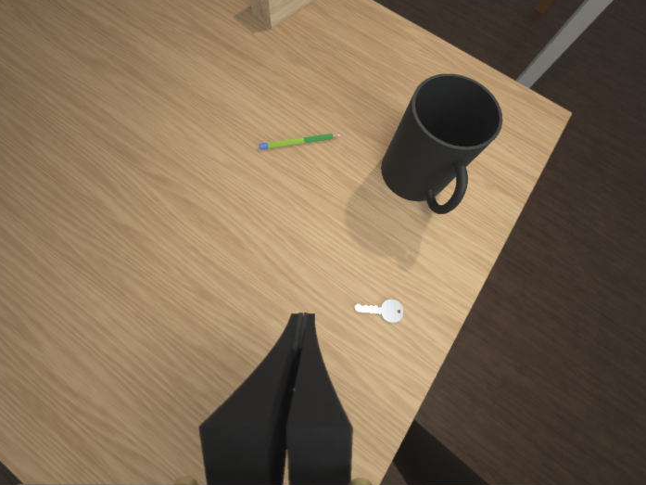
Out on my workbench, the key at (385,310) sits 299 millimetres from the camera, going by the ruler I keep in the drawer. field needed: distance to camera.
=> 299 millimetres
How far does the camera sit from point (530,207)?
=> 1448 millimetres
